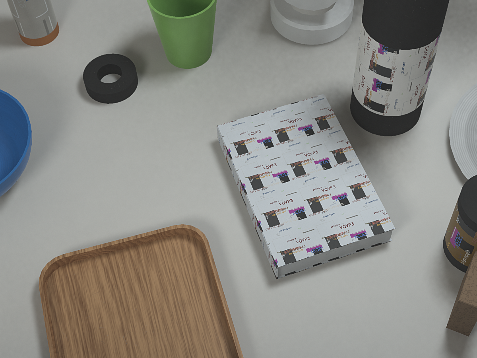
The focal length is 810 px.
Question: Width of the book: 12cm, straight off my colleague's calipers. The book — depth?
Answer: Around 77.6cm

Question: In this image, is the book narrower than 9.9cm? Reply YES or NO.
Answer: NO

